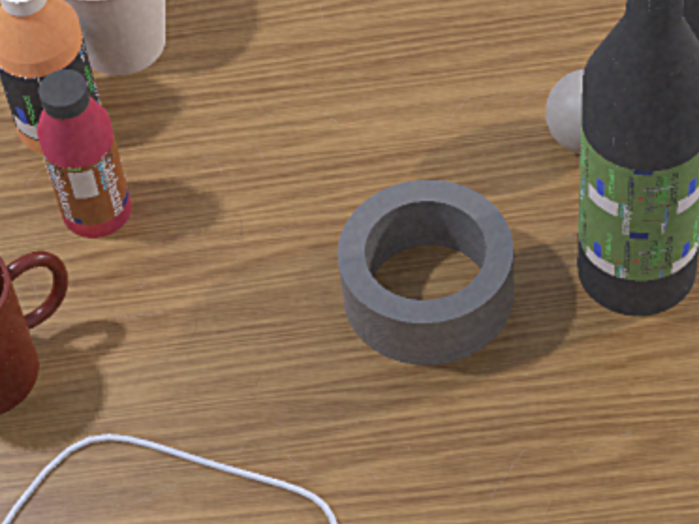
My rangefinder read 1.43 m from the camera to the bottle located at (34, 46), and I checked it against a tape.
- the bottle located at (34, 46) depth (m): 1.43
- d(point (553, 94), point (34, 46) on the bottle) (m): 0.35
